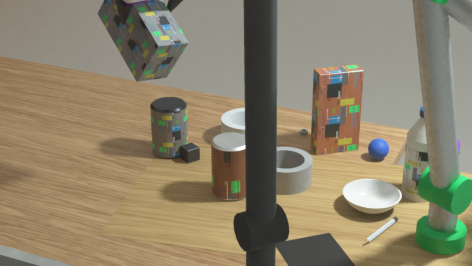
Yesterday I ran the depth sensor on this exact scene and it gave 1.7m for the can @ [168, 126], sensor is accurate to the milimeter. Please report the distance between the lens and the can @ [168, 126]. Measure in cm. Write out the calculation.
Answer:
Depth ≈ 170.0 cm (from the question)
So the depth is 170.0 cm.
